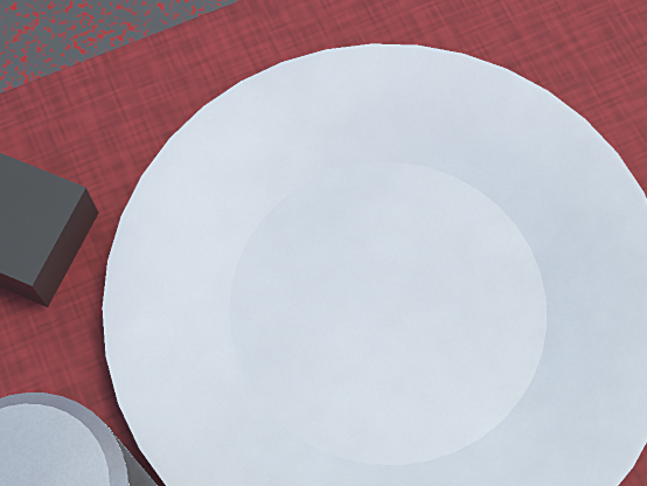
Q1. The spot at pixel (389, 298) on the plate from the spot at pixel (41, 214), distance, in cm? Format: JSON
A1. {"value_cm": 13.5}

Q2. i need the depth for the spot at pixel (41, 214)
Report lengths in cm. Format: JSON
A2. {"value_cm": 45.3}

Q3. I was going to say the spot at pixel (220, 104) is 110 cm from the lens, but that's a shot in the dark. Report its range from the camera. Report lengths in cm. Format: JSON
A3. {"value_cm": 47.5}

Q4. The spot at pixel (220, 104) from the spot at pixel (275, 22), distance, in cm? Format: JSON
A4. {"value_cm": 5.6}

